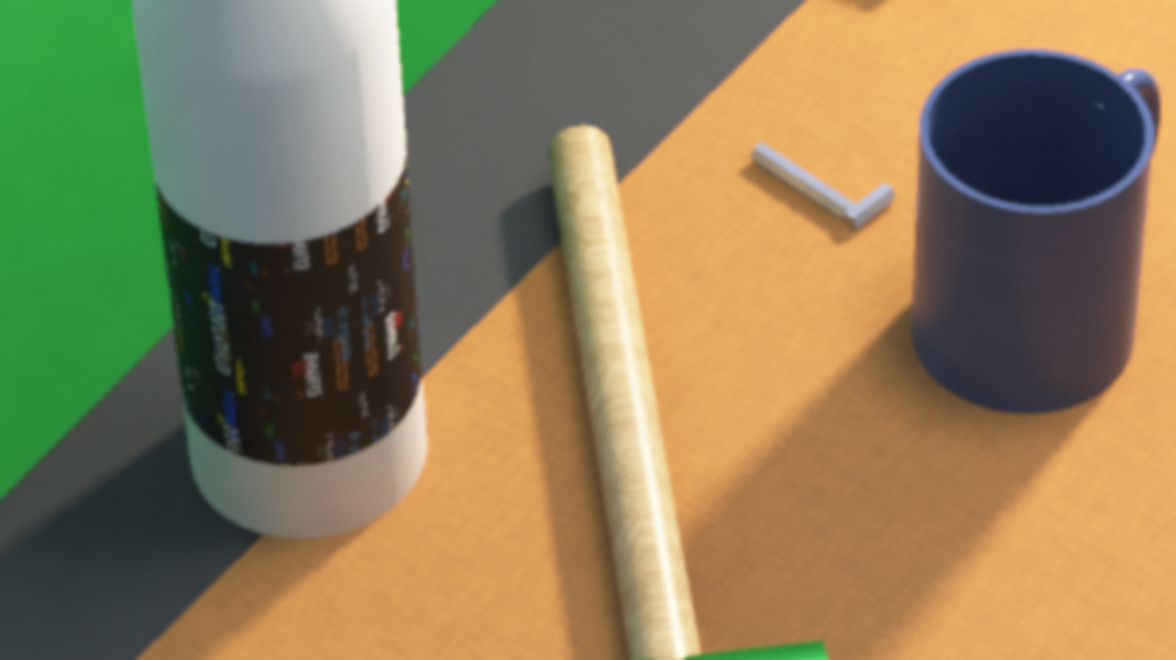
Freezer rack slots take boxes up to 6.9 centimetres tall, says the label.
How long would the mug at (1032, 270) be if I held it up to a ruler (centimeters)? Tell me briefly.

Approximately 14 centimetres.

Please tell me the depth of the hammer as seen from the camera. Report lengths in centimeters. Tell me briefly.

It's roughly 163 centimetres from the lens.

